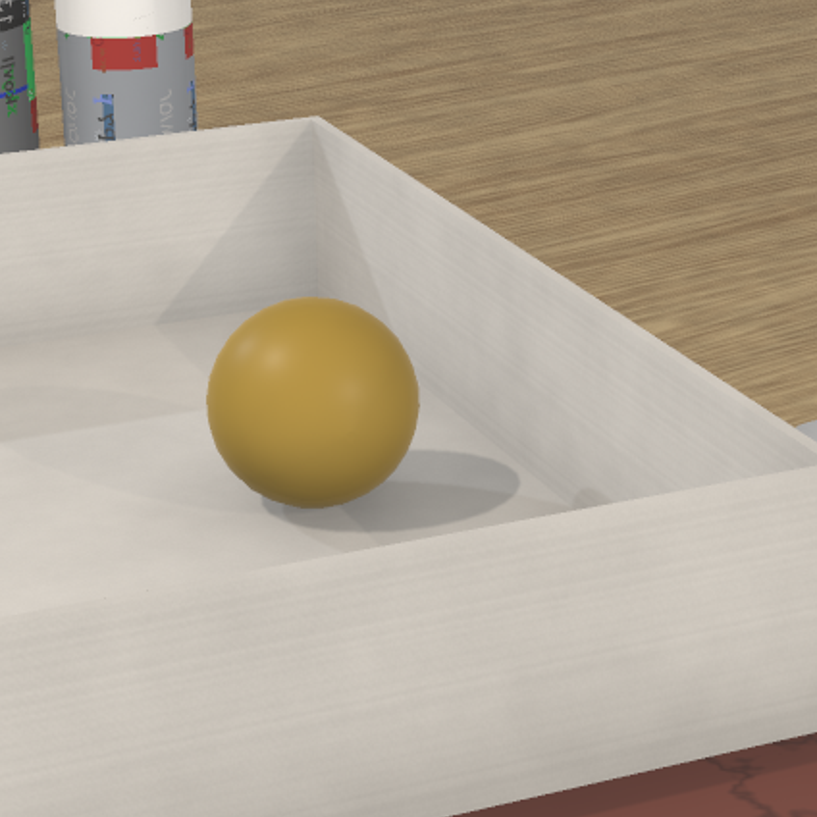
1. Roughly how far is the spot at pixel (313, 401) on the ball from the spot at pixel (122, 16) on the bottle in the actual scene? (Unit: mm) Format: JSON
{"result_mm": 318}
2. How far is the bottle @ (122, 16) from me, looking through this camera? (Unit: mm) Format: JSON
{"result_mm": 1125}
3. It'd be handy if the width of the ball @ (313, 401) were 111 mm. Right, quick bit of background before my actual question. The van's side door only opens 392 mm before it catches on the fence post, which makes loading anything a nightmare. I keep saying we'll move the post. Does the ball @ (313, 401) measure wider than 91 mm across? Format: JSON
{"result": false}
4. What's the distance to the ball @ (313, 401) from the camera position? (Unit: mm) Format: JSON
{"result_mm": 863}
